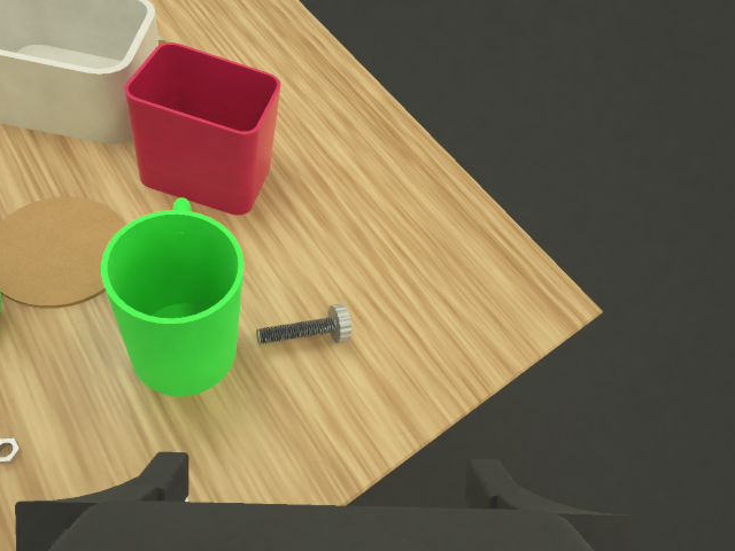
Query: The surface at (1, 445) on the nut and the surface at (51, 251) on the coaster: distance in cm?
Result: 13.9 centimetres
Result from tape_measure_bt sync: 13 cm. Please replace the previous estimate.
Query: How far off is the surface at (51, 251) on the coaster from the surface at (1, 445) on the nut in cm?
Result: 13 centimetres
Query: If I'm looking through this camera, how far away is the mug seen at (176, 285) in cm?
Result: 30.7 centimetres
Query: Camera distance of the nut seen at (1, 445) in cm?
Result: 25.4 centimetres
